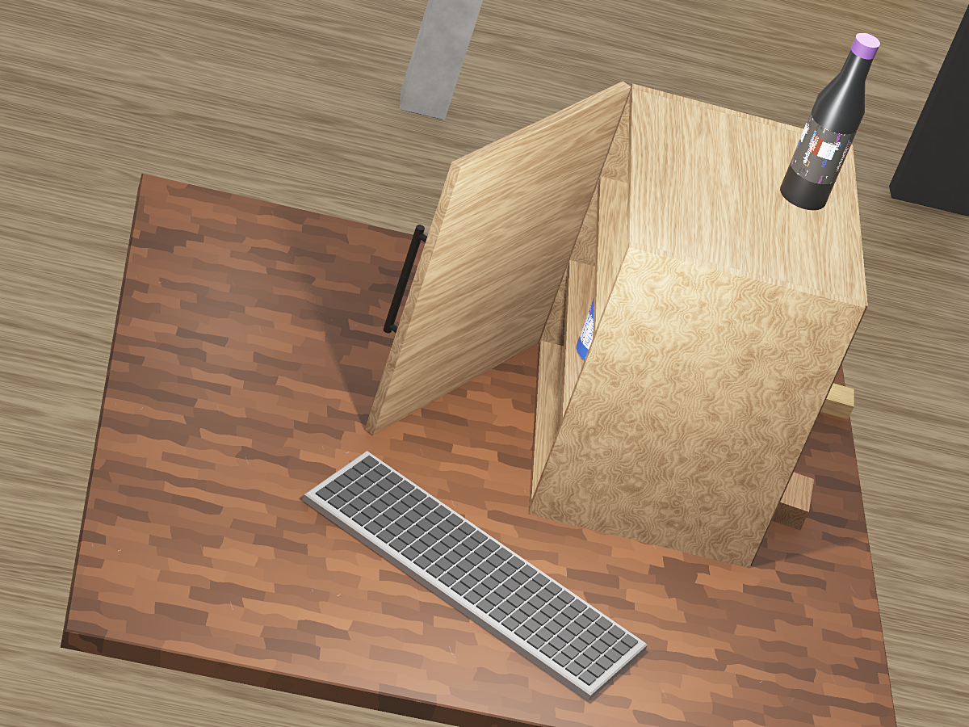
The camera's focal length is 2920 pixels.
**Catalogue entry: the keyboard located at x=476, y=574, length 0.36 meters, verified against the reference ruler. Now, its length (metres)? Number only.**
0.36

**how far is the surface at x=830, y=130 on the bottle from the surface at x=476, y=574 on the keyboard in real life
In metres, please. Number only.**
0.57

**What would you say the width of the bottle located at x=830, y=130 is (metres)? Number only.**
0.05

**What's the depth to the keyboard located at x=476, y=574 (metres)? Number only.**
2.92

